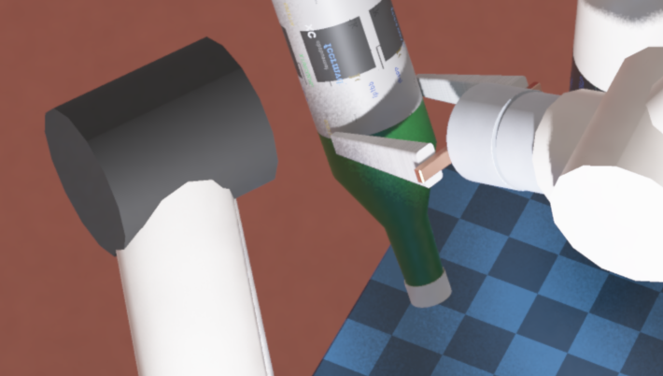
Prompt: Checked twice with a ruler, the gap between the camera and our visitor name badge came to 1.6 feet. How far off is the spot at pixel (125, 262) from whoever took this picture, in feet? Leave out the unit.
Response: 4.2

